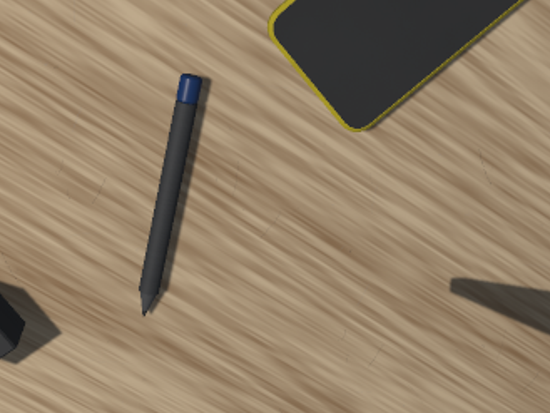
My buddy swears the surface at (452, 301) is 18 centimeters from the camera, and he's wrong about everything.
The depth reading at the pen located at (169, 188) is 41.1 centimeters.
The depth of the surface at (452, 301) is 45.7 centimeters.
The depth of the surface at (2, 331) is 40.3 centimeters.
